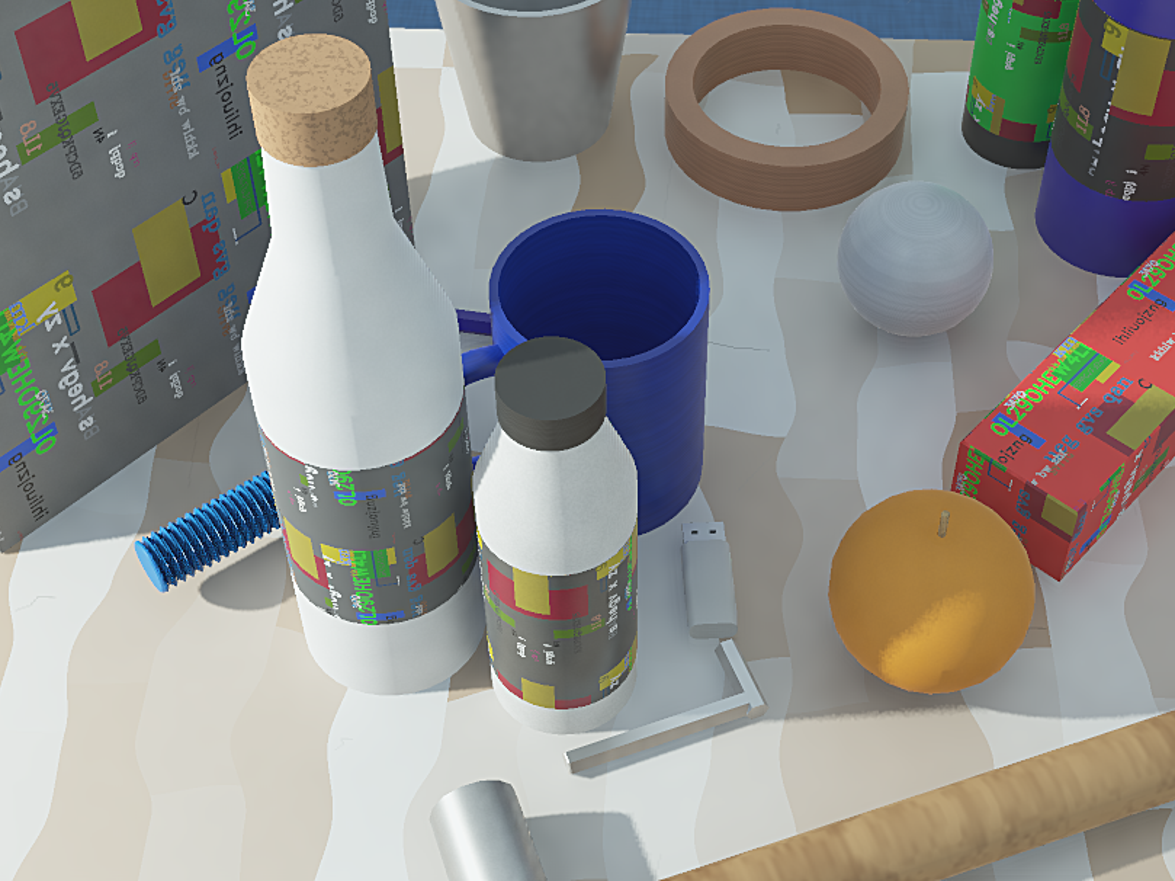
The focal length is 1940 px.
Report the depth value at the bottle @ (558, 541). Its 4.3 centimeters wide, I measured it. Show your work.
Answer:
True size ≈ 4.3 cm (as stated)
Edge pixels: (478, 534), (636, 534)
Apparent size = 636 - 478 = 158 px
Distance = focal length * true size / apparent size = 1940 * 4.3 / 158 = 52.8 cm
